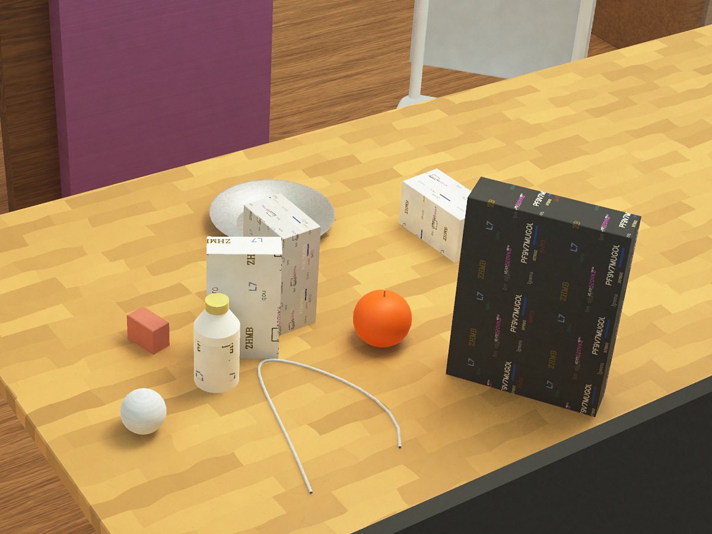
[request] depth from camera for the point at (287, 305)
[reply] Close to 6.3 ft.
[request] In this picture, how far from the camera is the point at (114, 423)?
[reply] The depth is 5.8 ft.
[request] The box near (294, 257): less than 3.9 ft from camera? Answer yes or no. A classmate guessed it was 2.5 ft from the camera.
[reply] No
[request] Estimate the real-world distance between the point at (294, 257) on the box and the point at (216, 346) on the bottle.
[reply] About 0.6 ft, straight-line.
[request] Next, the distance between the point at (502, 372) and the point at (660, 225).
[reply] 1.7 ft or so.
